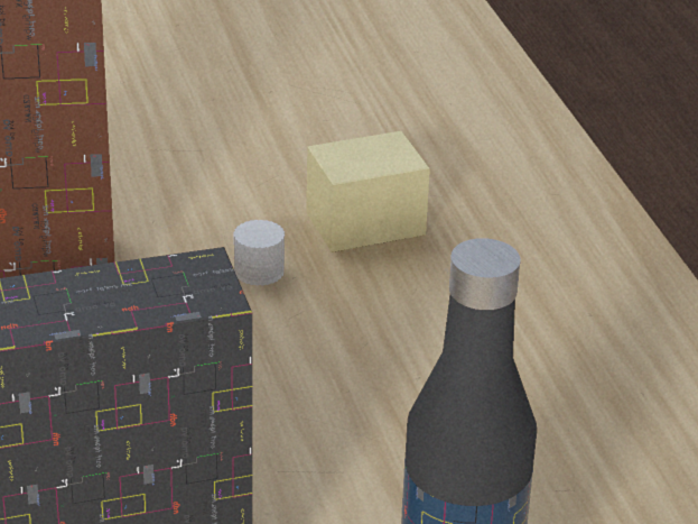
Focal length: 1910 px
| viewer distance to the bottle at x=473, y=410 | 84.6 cm |
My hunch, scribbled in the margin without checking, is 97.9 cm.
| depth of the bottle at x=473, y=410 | 84.6 cm |
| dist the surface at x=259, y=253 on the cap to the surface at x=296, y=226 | 7.6 cm |
